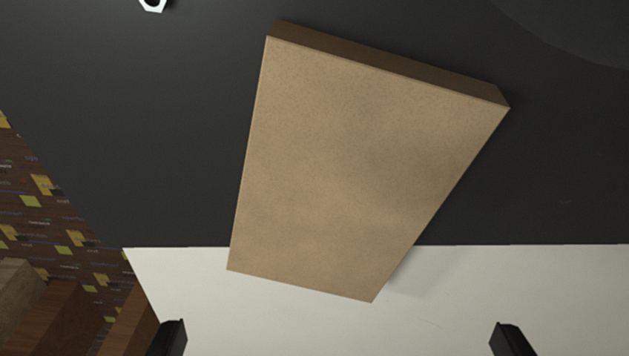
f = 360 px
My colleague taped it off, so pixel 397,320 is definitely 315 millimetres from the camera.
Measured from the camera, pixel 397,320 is 315 millimetres away.
